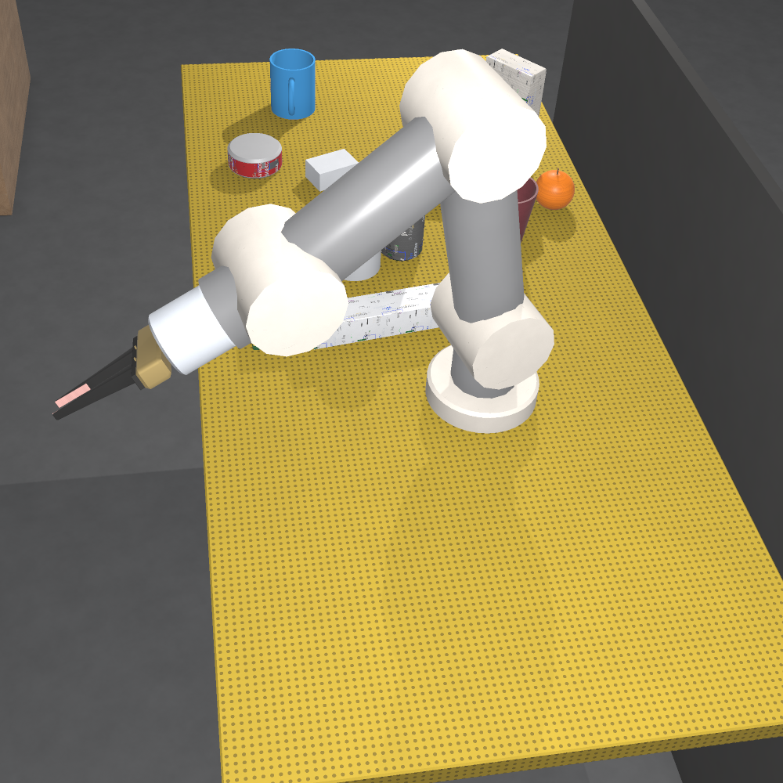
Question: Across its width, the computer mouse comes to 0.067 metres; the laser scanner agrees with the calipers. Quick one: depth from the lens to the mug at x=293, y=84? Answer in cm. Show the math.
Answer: Actual size ≈ 7.4 cm
Edges: (270, 84), (315, 84)
Size in the image = 315 - 270 = 45 px
Focal length ≈ 1110 px
Distance from the camera = focal length × actual size / size in the image = 1110 × 7.4 / 45 = 182.5 cm
